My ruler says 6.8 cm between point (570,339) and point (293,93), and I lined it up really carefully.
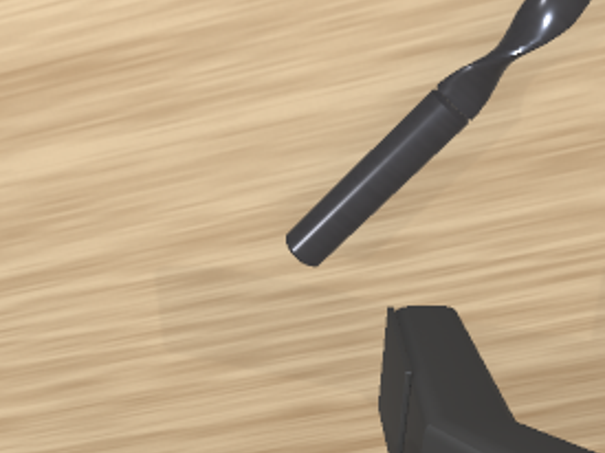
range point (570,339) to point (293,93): 6.8 cm
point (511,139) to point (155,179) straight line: 5.6 cm
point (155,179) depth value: 14 cm
